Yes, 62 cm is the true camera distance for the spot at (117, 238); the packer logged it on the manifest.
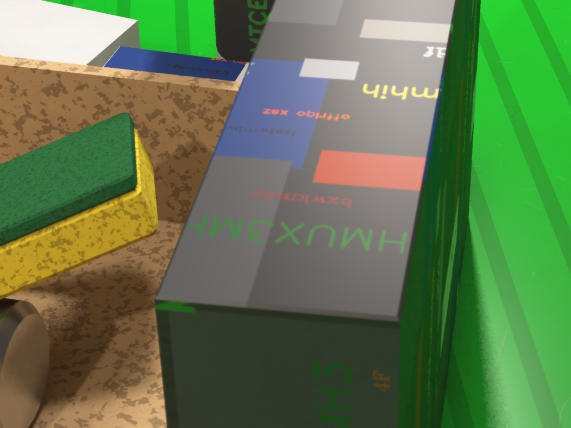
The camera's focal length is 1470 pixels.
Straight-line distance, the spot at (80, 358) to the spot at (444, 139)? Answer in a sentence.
Measured point to point, the spot at (80, 358) and the spot at (444, 139) are 26.9 cm apart.

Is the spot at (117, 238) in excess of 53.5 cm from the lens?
Yes.

